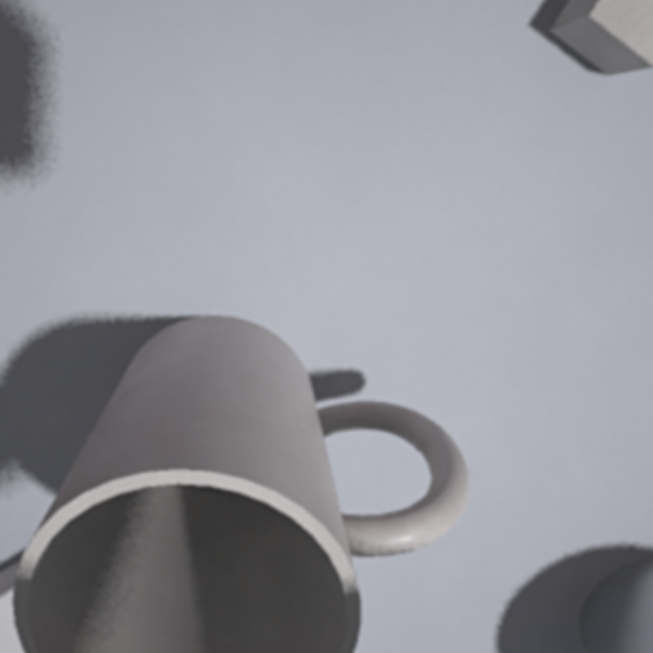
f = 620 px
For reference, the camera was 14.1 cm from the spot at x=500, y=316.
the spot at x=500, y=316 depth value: 14.1 cm
